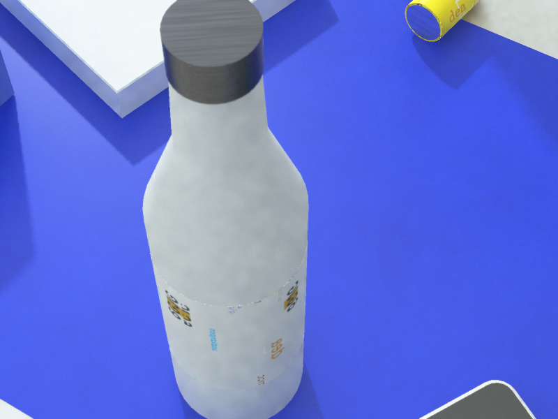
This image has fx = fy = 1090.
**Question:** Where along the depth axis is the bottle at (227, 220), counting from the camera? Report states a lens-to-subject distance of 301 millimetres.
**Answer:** 301 millimetres

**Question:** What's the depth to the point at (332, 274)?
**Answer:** 444 millimetres

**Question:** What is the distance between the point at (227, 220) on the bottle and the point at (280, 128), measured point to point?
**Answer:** 189 millimetres

